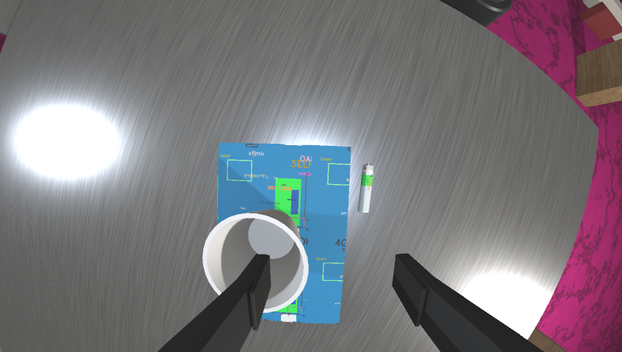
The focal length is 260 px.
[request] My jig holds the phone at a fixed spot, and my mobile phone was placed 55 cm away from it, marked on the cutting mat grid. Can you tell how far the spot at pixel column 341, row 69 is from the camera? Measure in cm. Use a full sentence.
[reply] The distance from the camera to the spot at pixel column 341, row 69 is 24.2 cm.
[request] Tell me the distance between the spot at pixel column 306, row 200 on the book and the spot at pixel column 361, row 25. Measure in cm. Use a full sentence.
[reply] The 3D distance between the spot at pixel column 306, row 200 on the book and the spot at pixel column 361, row 25 comes to 18.7 cm.
